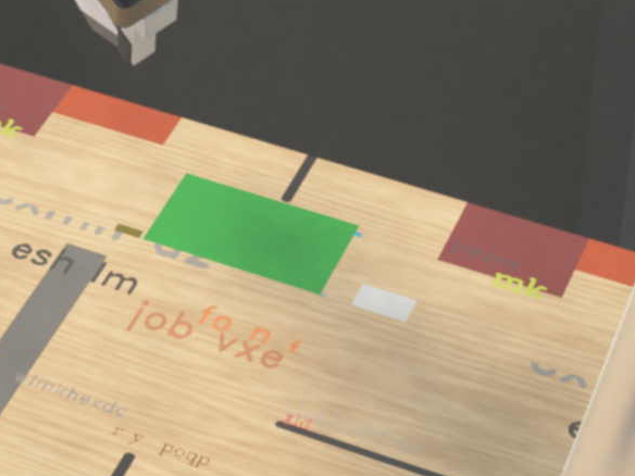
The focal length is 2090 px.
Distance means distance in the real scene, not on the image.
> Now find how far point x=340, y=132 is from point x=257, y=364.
1164 millimeters
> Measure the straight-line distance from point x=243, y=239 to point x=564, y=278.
188 millimeters
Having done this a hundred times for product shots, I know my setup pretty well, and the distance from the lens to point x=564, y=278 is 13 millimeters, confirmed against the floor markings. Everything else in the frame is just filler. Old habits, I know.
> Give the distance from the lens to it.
Roughly 1194 millimeters. The 13 millimeters figure must have the wrong number or unit.
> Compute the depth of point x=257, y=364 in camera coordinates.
1156 millimeters
